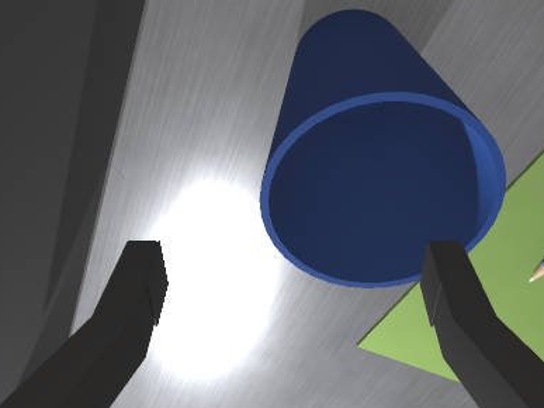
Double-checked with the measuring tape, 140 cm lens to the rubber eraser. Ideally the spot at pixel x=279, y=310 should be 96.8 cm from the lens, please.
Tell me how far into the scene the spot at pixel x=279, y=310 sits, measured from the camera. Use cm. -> about 38.8 cm
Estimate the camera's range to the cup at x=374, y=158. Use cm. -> about 25.7 cm
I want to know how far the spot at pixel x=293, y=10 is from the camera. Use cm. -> about 25.6 cm
